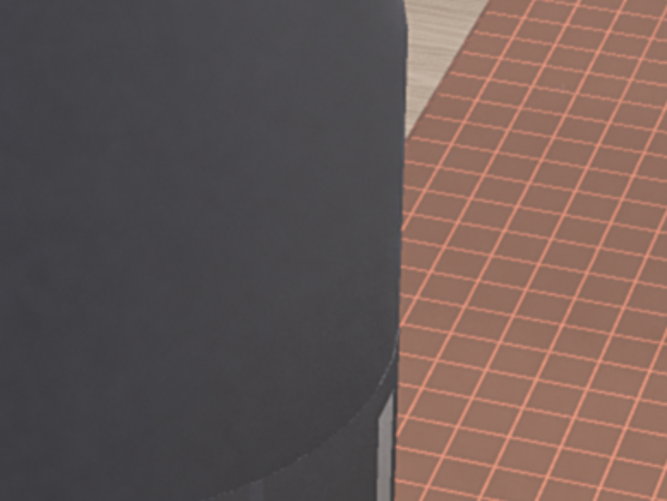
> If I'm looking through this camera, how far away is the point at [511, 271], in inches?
About 25.4 inches
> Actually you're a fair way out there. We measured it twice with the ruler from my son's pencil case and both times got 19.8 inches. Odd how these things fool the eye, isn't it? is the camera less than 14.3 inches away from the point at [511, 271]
No
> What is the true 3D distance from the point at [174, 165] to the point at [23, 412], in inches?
About 0.9 inches
